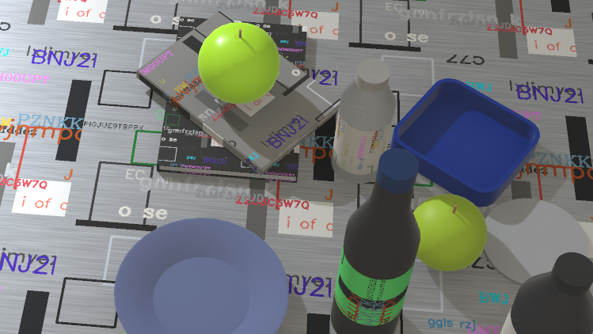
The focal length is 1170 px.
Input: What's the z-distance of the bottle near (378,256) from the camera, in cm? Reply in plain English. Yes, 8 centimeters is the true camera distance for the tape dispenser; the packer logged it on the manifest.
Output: Close to 92.9 centimeters.
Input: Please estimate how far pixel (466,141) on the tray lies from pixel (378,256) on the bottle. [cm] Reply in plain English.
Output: Around 29.6 centimeters, point to point.
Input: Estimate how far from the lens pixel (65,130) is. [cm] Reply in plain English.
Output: It's about 116.5 centimeters away.
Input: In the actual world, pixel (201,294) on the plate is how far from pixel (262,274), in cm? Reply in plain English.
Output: Estimated: 5.8 centimeters.
